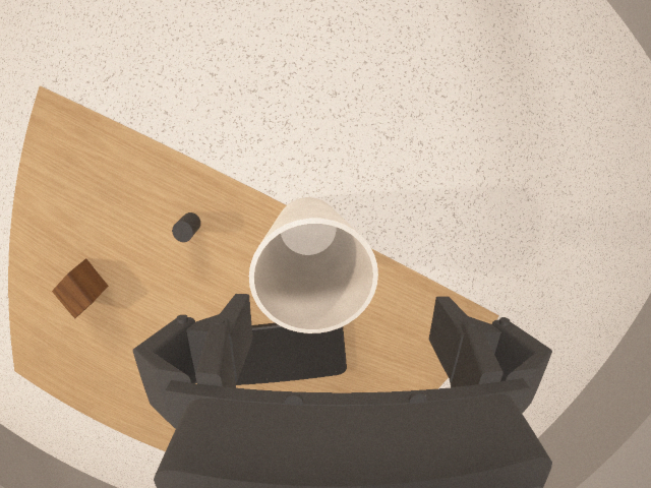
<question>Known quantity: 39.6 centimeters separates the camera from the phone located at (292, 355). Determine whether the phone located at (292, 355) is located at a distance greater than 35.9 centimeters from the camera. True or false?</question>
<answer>true</answer>
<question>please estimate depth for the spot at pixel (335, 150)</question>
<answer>32.3 centimeters</answer>
